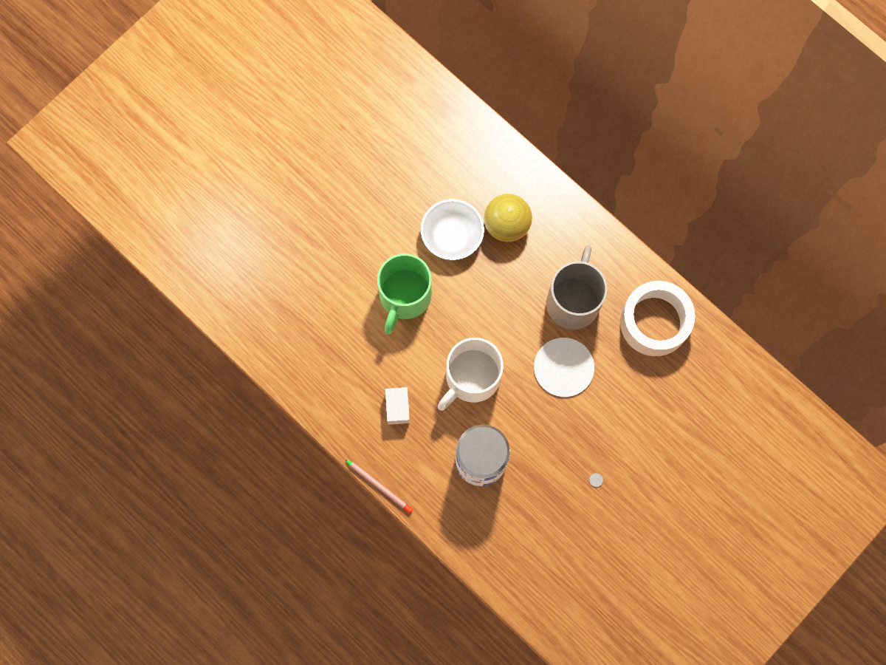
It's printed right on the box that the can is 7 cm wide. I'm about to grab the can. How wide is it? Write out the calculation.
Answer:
True span ≈ 7.0 cm, as given
No estimate is needed, so the answer is 7.0 cm.
